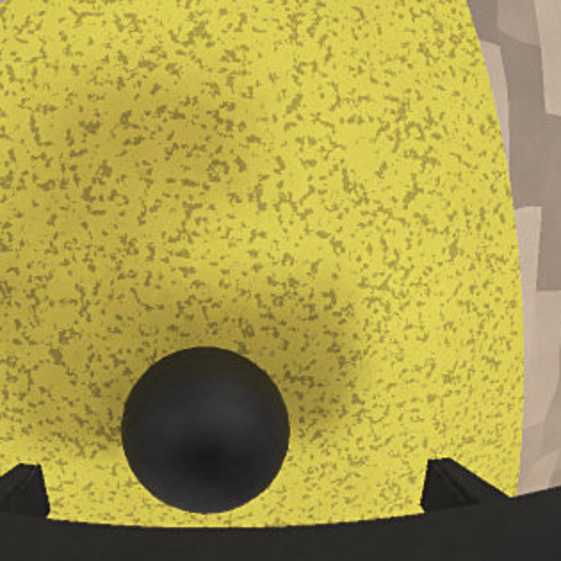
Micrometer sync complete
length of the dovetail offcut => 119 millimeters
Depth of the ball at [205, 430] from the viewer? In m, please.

0.117 m.

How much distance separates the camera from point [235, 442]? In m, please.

0.119 m.

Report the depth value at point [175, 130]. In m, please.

0.146 m.

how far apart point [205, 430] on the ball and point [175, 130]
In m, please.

0.098 m.

